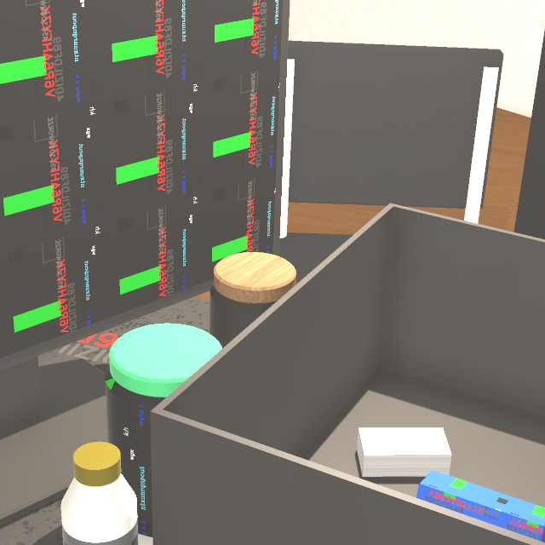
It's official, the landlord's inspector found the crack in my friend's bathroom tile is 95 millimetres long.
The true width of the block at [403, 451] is 42 millimetres.
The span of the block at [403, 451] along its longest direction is 75 millimetres.
